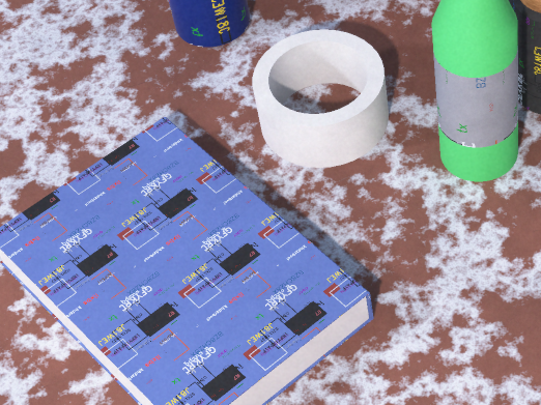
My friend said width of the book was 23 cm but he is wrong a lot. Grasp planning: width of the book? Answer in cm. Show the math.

Depth ≈ 104.1 cm
Endpoints: (95, 360), (260, 198)
Apparent span = sqrt((260 - 95)^2 + (360 - 198)^2) = 231 px
Focal length ≈ 1480 px
Physical span = depth * apparent span / focal length = 104.1 * 231 / 1480 = 16.2 cm
